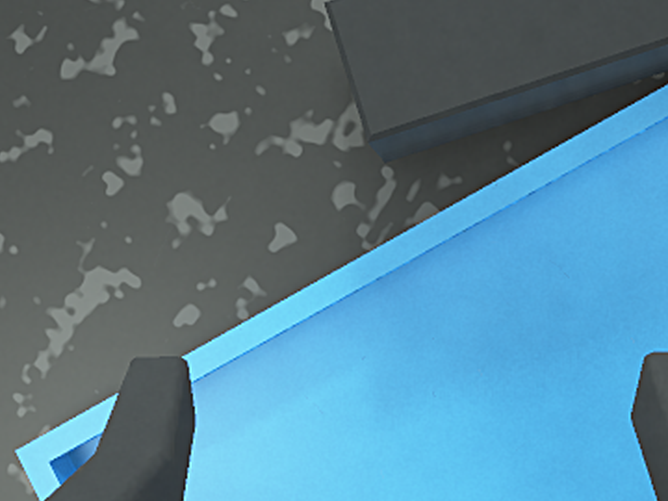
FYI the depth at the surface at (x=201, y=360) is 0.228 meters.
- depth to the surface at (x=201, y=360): 0.228 meters
